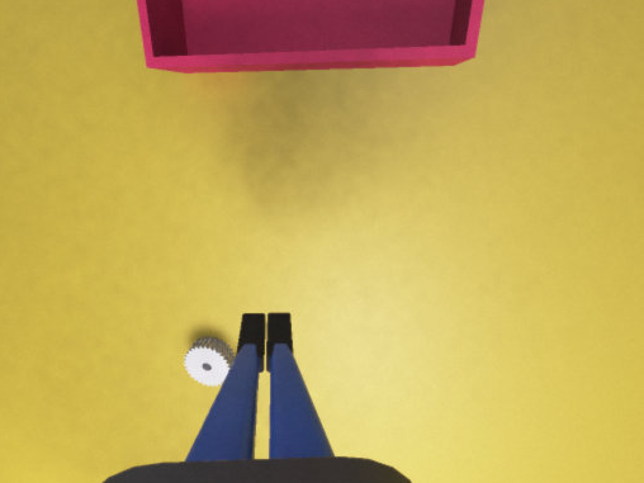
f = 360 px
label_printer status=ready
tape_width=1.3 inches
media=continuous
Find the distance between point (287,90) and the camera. about 6.4 inches
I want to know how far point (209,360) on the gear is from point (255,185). about 4.3 inches
